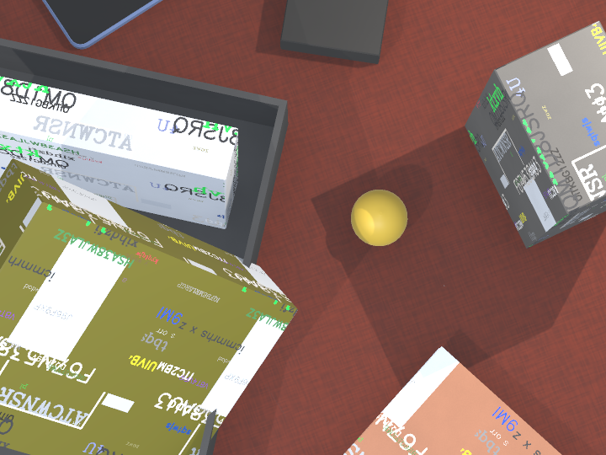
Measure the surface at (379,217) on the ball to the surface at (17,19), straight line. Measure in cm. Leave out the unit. 30.6
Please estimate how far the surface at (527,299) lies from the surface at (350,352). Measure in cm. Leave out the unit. 13.1
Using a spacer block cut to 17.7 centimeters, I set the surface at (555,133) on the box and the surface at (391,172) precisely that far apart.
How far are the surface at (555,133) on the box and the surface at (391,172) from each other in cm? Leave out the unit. 17.7
